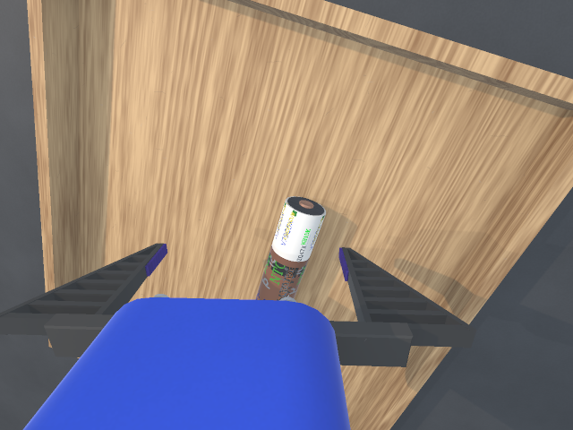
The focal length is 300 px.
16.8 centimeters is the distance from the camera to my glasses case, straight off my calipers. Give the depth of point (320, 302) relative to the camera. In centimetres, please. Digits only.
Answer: 18.3
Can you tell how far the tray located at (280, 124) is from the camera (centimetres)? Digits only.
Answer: 14.7
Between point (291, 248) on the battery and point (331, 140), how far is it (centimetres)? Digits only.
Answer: 5.6
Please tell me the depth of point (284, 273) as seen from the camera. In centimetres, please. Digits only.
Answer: 15.5
